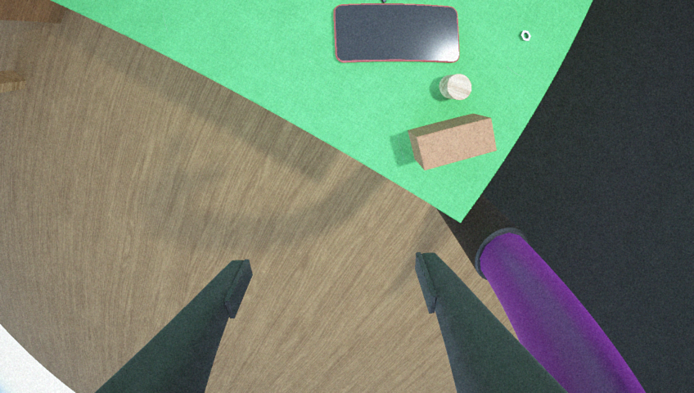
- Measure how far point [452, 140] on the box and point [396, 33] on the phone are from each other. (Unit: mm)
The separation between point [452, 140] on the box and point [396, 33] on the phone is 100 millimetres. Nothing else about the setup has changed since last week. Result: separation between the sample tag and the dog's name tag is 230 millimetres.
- Point [452, 140] on the box and point [396, 33] on the phone are 100 millimetres apart.
